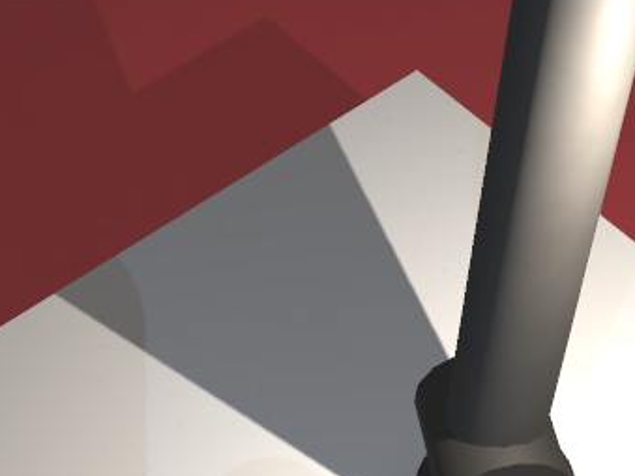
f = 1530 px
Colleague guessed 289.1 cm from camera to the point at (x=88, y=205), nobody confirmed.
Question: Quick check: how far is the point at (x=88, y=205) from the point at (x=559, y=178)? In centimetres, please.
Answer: Roughly 173.7 cm

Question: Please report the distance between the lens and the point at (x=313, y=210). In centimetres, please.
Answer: Roughly 141.7 cm

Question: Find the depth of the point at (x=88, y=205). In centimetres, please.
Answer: Roughly 252.3 cm

